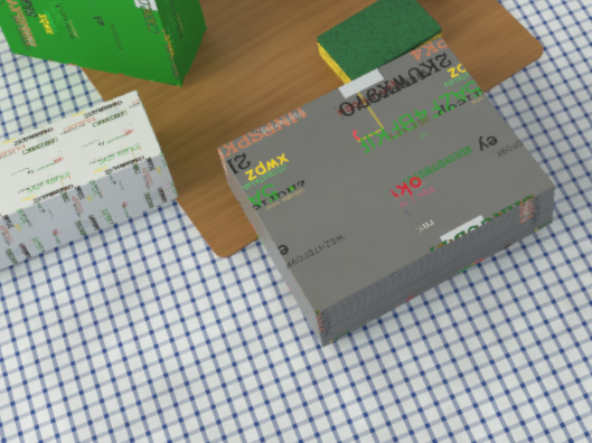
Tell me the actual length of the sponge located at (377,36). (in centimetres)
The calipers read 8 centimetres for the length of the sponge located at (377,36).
8 centimetres
